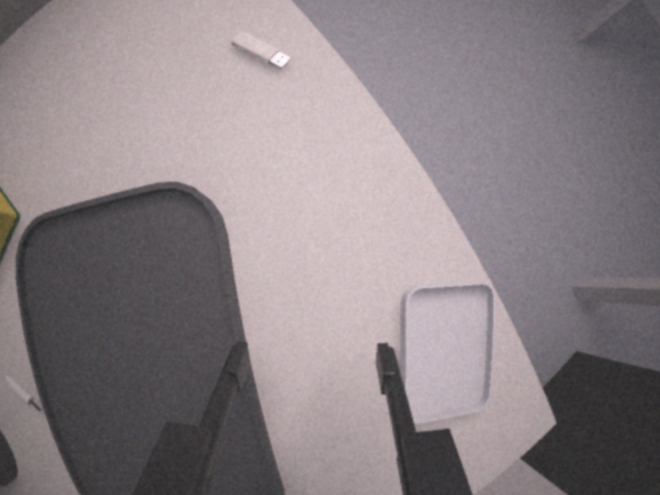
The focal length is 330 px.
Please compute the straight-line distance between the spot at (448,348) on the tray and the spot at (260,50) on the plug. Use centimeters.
27.4 centimetres

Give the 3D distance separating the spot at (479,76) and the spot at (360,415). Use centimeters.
146.1 centimetres

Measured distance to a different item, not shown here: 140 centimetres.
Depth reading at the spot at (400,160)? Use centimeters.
23.6 centimetres

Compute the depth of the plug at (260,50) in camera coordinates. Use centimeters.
22.4 centimetres

